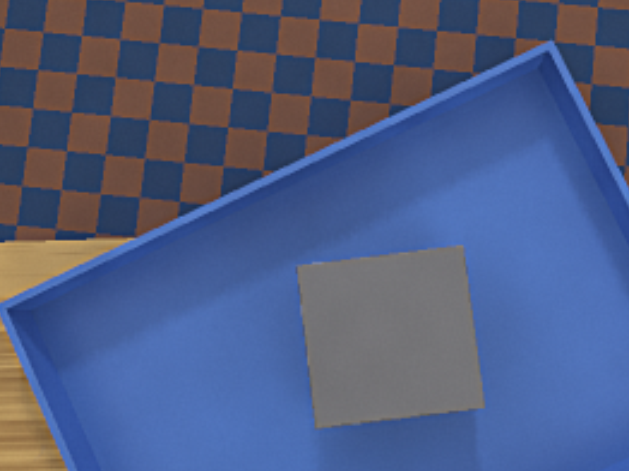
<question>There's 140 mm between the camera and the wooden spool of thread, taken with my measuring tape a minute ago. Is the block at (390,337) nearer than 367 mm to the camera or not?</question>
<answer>Yes</answer>
